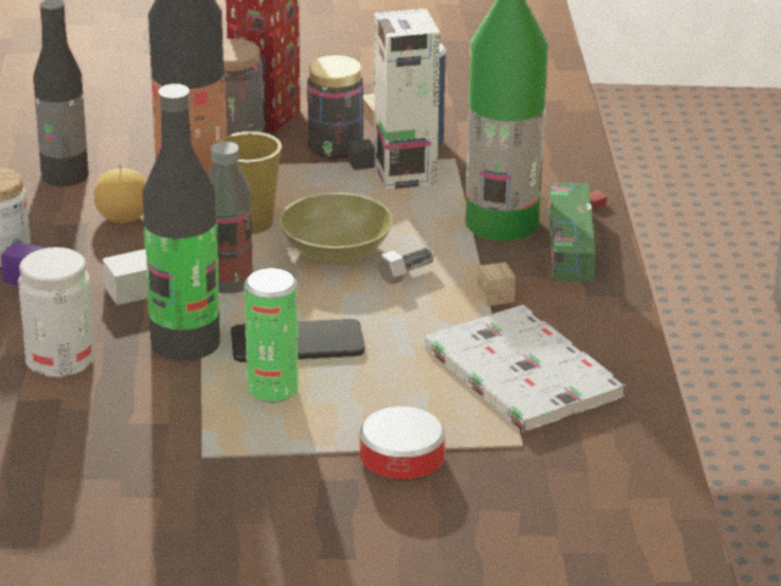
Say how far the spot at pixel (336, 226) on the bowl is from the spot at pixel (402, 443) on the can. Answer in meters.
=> 0.49 m
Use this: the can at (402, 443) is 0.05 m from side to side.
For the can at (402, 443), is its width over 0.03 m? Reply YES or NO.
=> YES
